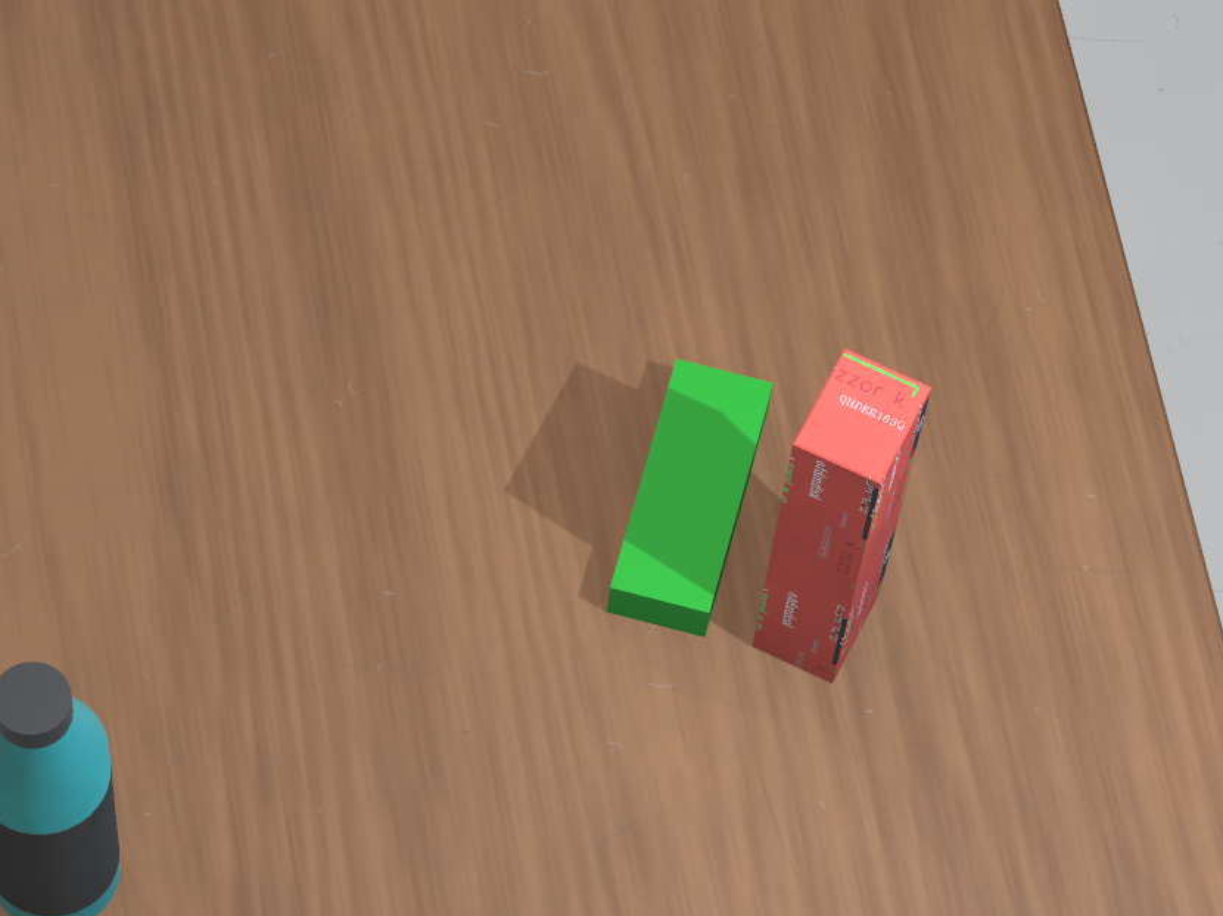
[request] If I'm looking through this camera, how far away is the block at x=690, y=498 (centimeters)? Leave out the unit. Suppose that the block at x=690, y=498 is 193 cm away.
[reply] 193
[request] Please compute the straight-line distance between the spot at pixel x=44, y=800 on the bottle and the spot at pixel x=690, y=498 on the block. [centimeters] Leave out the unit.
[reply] 33
